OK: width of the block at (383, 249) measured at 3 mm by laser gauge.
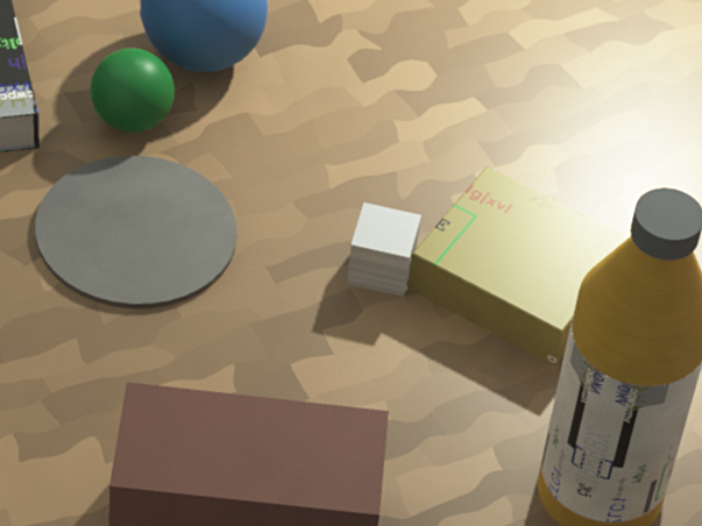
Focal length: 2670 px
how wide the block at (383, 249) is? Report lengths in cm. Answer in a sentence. It looks closer to 3 cm, so I'd double-check that 3 mm.
